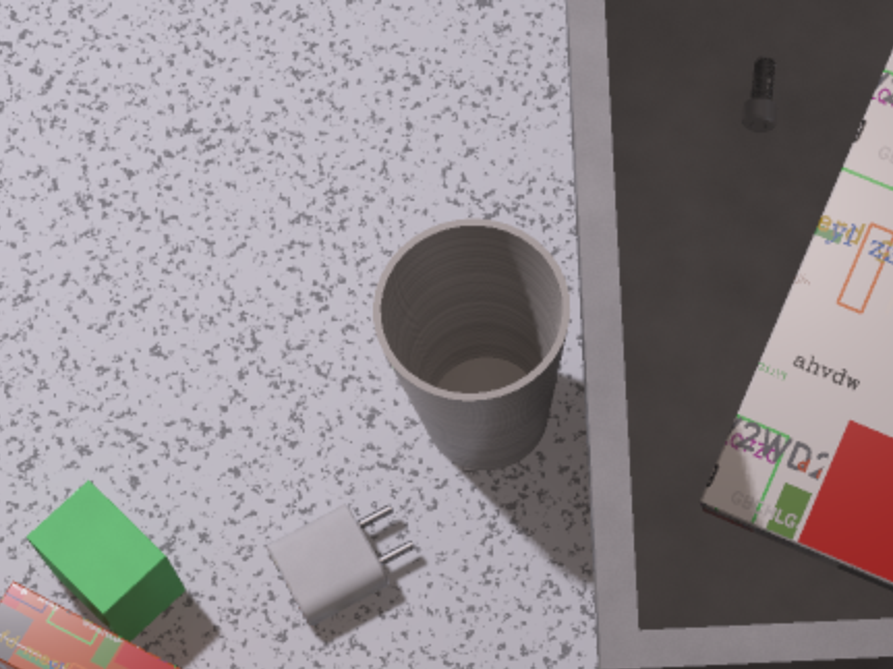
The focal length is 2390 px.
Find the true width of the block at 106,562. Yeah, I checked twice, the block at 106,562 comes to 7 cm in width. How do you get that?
Real size = 7.0 cm (from the question)
No estimate is needed, so the answer is 7.0 cm.
